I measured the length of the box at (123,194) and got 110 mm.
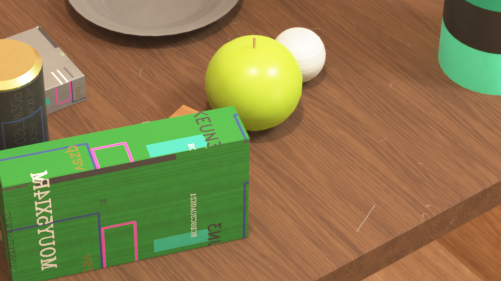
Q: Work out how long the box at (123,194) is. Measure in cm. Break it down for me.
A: Real size ≈ 11.0 cm (given)
No estimate is needed, so the answer is 11.0 cm.
